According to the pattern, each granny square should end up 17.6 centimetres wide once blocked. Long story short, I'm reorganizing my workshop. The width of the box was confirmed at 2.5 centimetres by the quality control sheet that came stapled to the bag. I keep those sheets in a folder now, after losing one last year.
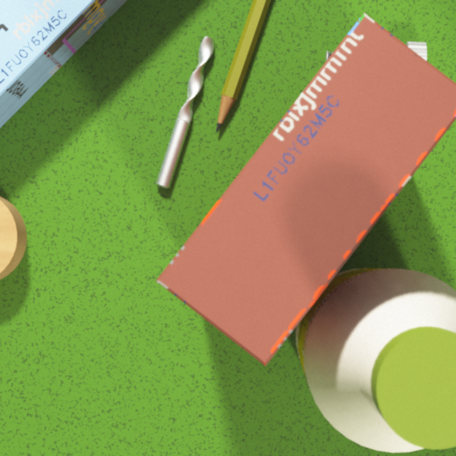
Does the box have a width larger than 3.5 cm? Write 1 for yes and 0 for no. 0
